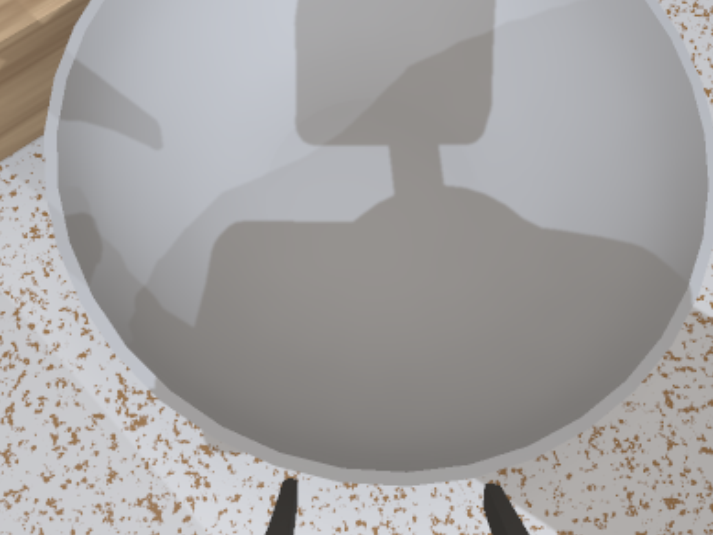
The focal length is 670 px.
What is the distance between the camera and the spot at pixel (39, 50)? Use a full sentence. Relative to the camera, the spot at pixel (39, 50) sits at a depth of 17.9 cm.
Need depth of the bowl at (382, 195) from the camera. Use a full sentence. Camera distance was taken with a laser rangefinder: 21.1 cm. Measured from the camera, the bowl at (382, 195) is 21.1 cm away.
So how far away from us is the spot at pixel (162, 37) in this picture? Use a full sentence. The spot at pixel (162, 37) sits 19.2 cm from the camera.
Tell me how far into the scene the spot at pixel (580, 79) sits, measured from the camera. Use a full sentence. Measured from the camera, the spot at pixel (580, 79) is 20.6 cm away.
